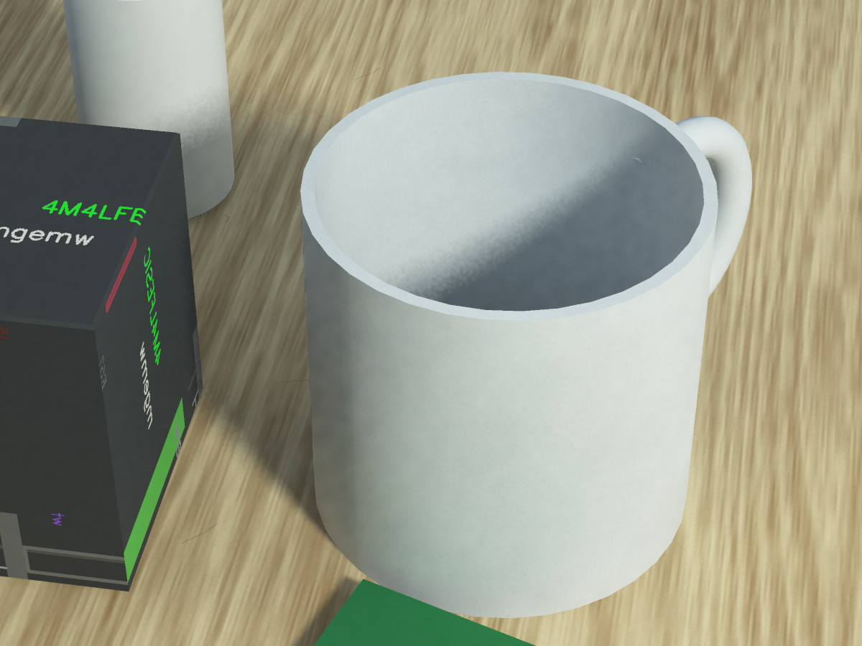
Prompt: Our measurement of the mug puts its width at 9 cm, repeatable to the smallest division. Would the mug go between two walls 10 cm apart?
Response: yes

